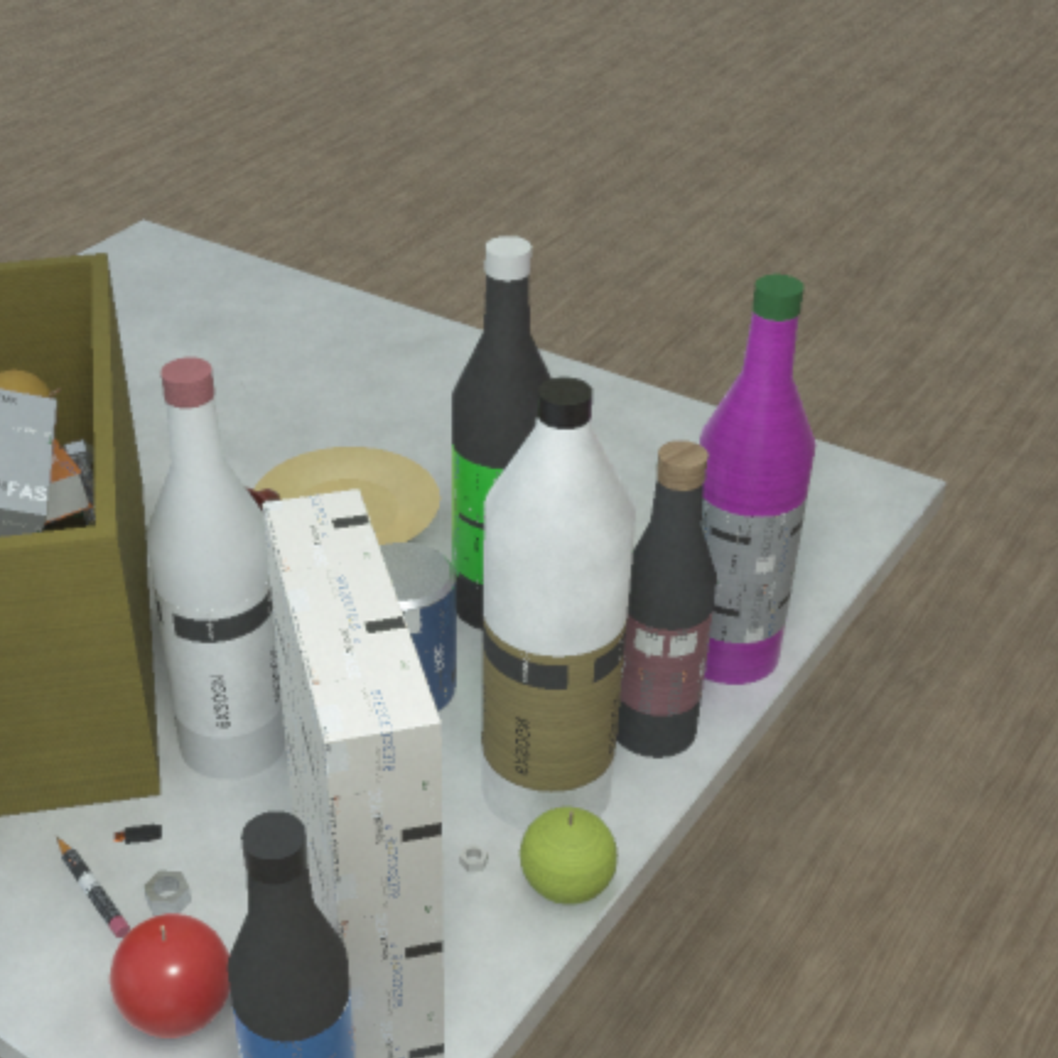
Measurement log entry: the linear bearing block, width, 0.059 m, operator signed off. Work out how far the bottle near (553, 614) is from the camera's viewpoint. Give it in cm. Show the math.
Physical size ~ 8.4 cm
Edges: (485, 604), (628, 606)
Size in pixels = sqrt((628 - 485)**2 + (606 - 604)**2) = 143 px
Focal length ~ 1540 px
Depth = focal length * physical size / size in pixels = 1540 * 8.4 / 143 = 90.5 cm
